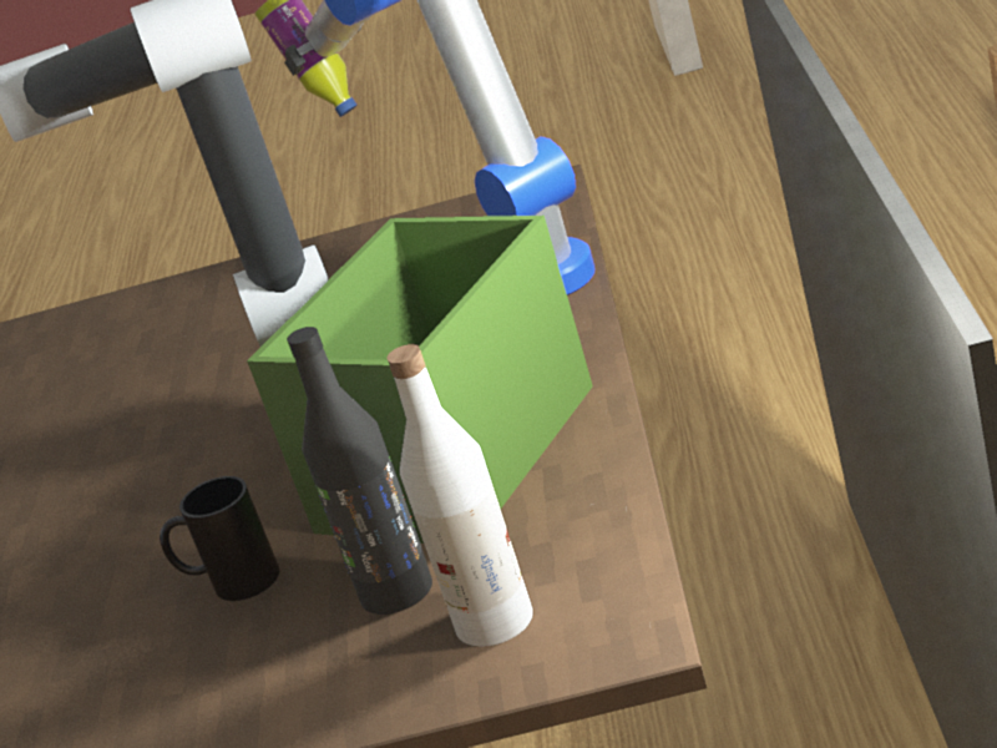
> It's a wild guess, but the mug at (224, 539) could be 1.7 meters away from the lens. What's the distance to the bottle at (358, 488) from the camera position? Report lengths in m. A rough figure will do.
1.7
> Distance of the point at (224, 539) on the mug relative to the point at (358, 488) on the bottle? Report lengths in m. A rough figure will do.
0.2
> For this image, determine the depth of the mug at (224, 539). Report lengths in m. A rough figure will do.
1.9
